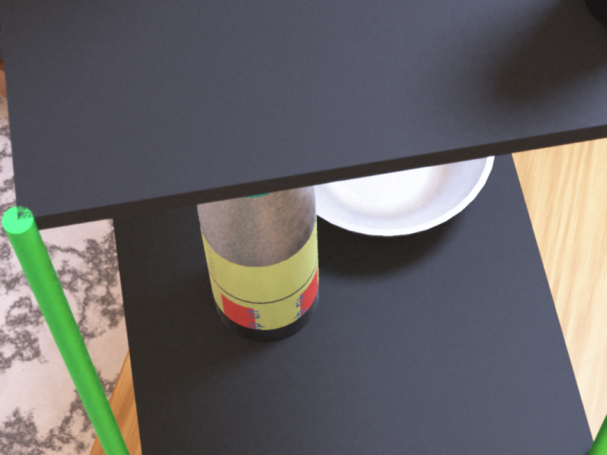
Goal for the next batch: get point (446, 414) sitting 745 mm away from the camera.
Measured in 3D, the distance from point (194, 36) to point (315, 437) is 298 mm.
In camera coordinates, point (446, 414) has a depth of 656 mm.
